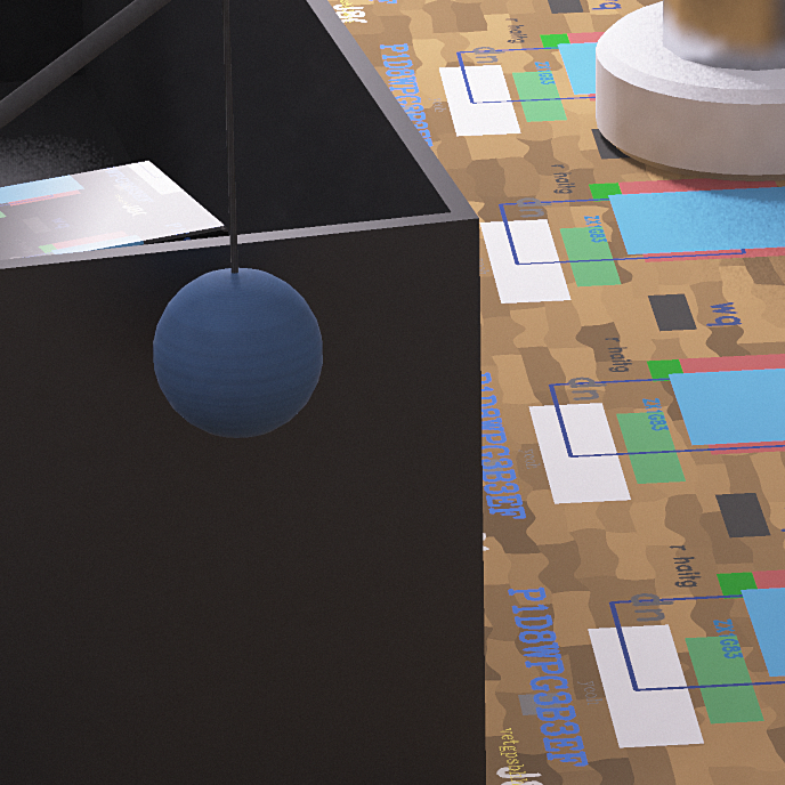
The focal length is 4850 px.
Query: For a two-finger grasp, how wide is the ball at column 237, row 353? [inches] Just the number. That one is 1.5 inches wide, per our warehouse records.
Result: 1.5
